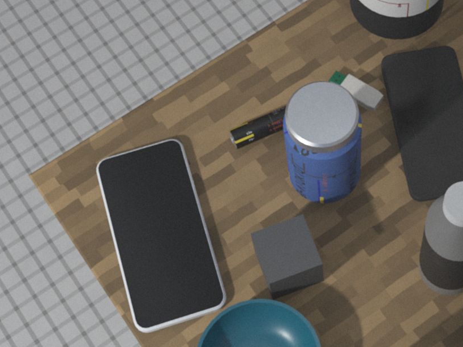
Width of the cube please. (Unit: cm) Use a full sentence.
The true width of the cube is 4.7 cm.

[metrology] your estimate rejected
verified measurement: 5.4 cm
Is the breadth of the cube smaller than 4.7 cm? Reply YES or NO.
NO

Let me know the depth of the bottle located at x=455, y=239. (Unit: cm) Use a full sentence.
Measured from the camera, the bottle located at x=455, y=239 is 94.5 cm away.

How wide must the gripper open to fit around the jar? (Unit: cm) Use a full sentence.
For the jar, the width is 6.8 cm.

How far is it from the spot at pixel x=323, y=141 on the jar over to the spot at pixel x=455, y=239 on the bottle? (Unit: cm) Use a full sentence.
The straight-line distance between the spot at pixel x=323, y=141 on the jar and the spot at pixel x=455, y=239 on the bottle is 14.4 cm.

